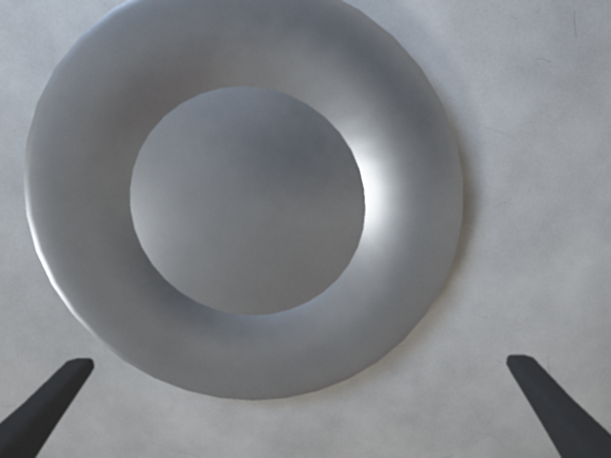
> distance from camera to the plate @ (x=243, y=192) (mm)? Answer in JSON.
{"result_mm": 223}
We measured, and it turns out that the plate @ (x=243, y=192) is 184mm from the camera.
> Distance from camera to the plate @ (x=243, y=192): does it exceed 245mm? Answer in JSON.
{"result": false}
